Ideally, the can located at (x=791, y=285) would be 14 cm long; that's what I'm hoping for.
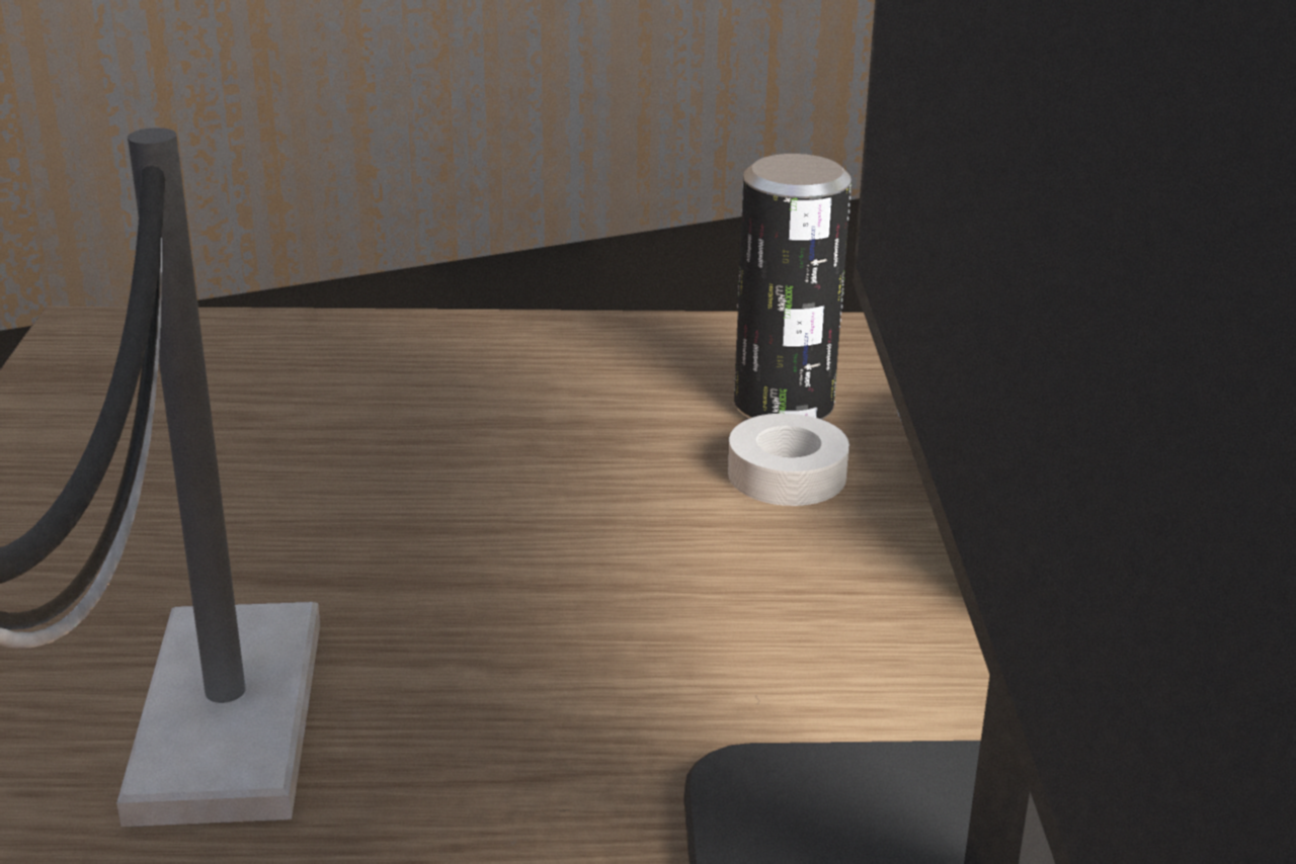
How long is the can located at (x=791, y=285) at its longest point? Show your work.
Distance ≈ 86.2 cm
Endpoints: (787, 412), (798, 154)
Size in the image = √((798 - 787)² + (412 - 154)²) = 258 px
Focal length ≈ 1710 px
Real size = distance · size in the image / focal length = 86.2 · 258 / 1710 = 13.0 cm
